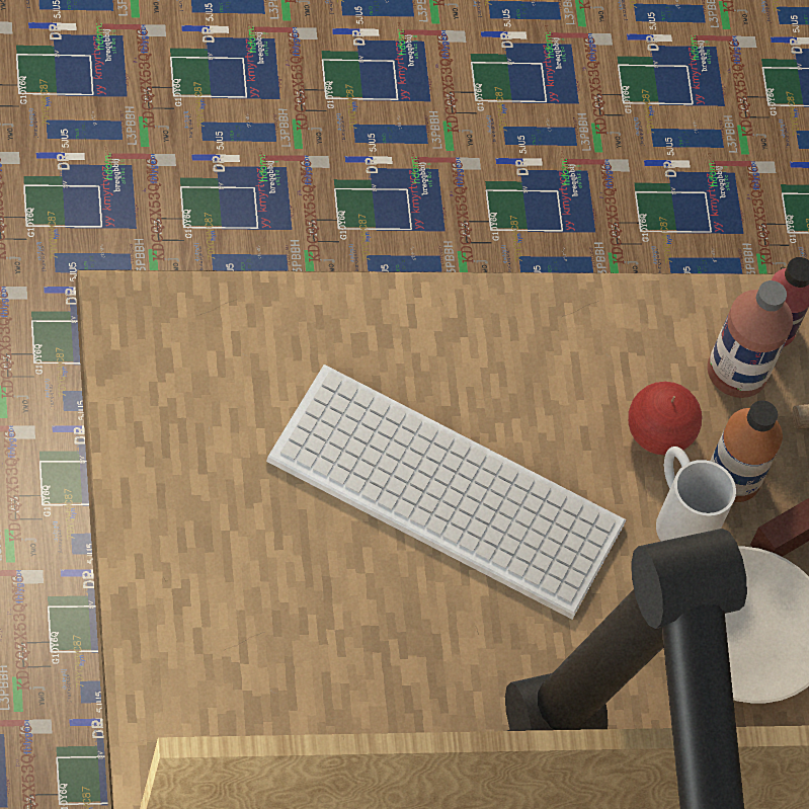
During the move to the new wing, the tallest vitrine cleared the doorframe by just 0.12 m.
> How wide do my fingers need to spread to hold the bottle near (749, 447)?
around 0.06 m
